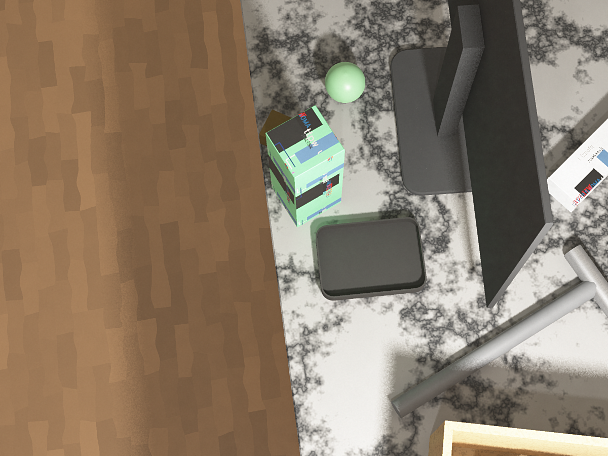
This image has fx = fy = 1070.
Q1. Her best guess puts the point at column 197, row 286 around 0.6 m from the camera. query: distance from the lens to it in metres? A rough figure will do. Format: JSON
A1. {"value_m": 2.3}

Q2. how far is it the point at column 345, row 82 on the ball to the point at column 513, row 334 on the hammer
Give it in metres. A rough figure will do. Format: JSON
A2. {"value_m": 0.4}

